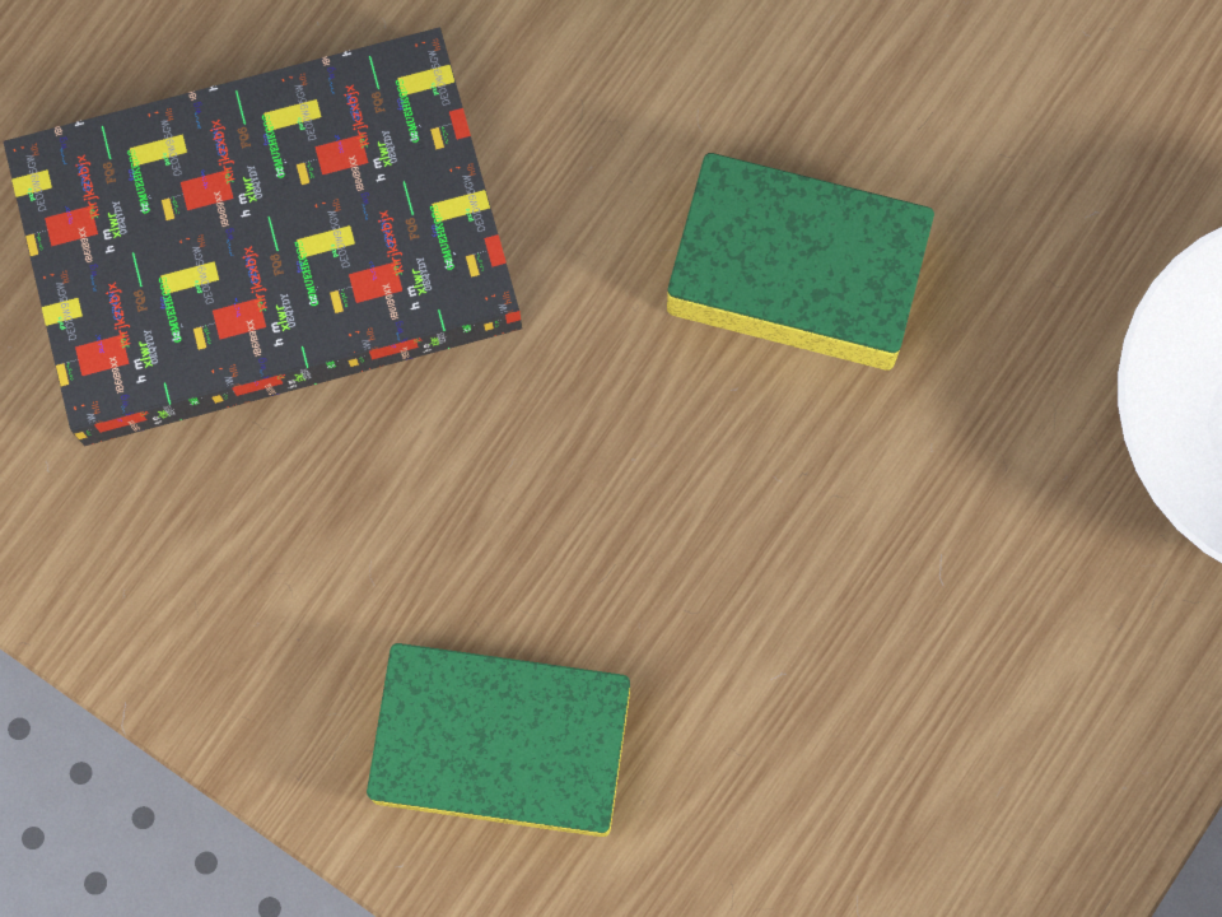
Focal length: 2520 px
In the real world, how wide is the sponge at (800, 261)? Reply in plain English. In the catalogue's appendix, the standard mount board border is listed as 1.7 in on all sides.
That'd be about 4.3 in.

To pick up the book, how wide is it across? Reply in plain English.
Maybe 5.9 in.

